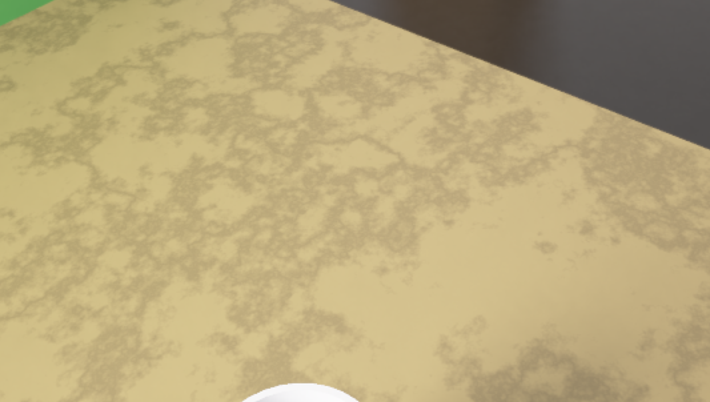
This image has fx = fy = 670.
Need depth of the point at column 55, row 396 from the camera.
That's 0.391 metres.
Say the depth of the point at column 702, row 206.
Around 0.439 metres.
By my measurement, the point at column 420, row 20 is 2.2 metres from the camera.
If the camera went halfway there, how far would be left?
It works out to 1.1 metres.
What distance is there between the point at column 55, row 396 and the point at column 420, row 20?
1.984 metres
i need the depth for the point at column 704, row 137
It's 1.673 metres away.
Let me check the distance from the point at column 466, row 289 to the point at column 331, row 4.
Straight line: 0.365 metres.
